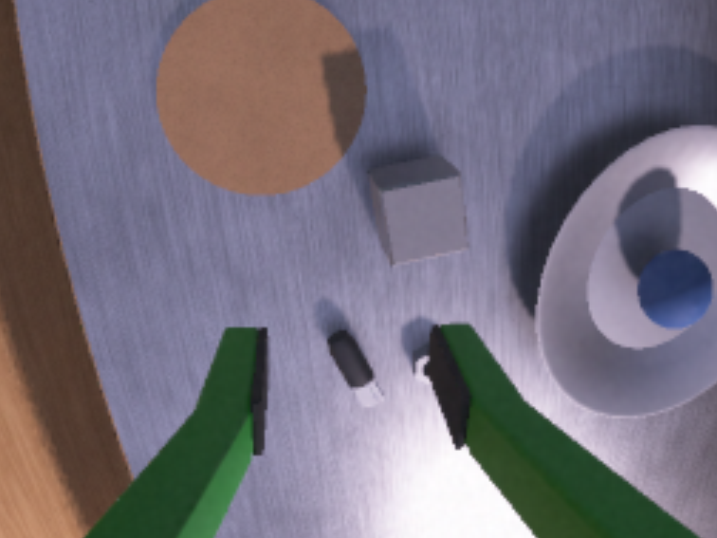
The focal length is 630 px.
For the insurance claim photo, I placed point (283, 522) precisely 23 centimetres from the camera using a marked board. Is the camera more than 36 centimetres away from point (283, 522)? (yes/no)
No.

